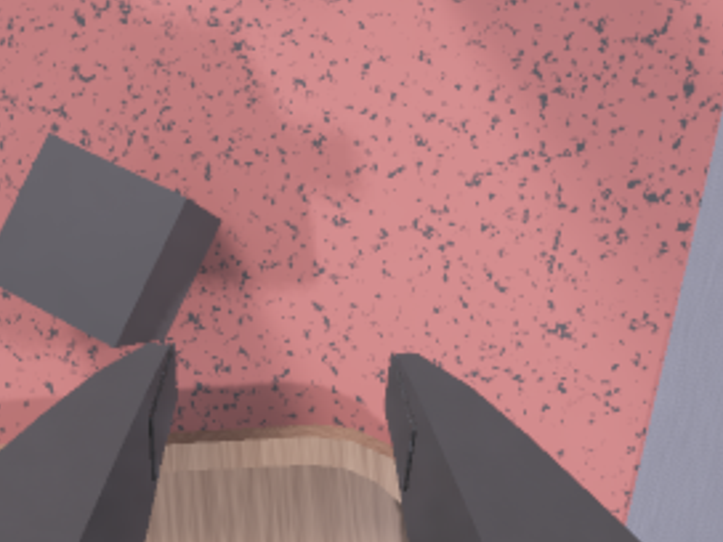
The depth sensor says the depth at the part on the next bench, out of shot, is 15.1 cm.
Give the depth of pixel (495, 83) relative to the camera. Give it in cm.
16.7 cm

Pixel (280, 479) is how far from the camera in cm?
15.7 cm

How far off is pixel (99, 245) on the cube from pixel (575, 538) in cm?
10.3 cm

